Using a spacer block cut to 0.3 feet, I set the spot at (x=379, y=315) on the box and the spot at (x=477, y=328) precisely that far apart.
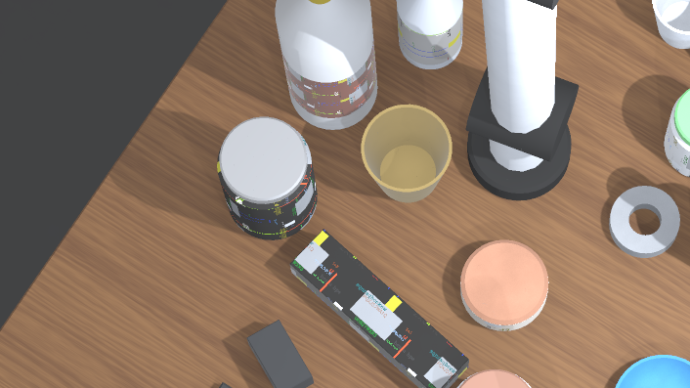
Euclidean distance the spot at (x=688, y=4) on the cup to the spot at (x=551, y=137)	0.9 feet
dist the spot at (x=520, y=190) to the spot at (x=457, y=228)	0.2 feet
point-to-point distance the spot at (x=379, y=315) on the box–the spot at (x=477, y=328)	0.3 feet
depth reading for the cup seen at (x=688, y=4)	8.1 feet
